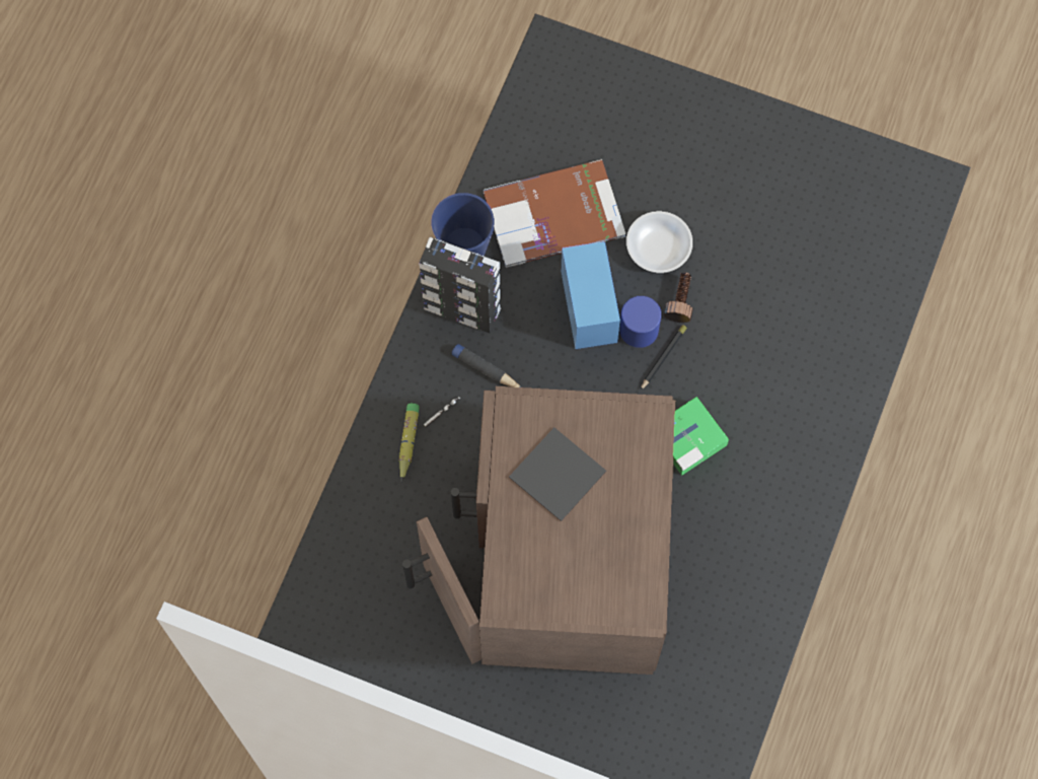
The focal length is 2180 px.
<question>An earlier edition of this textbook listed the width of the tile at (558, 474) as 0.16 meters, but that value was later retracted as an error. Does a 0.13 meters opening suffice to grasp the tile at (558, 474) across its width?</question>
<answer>yes</answer>
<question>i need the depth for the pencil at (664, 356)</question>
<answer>3 meters</answer>
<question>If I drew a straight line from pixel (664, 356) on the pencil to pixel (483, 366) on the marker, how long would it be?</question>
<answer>0.25 meters</answer>
